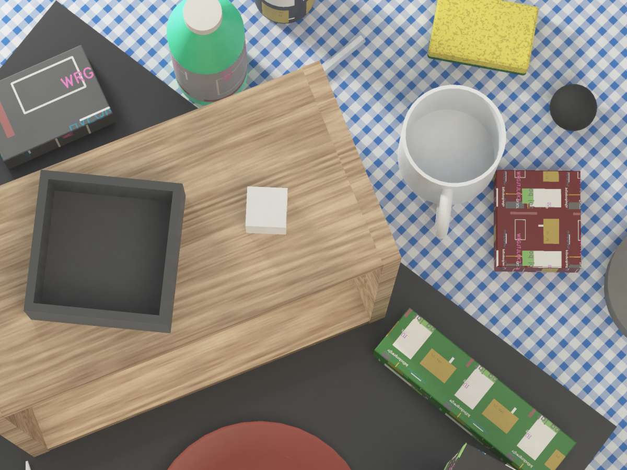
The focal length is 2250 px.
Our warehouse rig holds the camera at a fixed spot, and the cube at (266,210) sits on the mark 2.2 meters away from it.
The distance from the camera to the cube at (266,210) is 2.2 meters.
